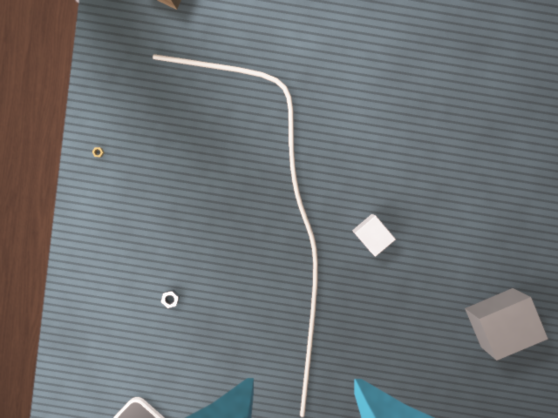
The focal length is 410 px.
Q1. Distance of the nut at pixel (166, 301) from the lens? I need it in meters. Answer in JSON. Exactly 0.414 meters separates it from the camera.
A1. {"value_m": 0.414}

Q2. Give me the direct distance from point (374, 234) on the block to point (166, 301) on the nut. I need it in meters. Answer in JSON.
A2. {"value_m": 0.216}

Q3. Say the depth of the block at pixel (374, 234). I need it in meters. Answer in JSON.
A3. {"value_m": 0.393}

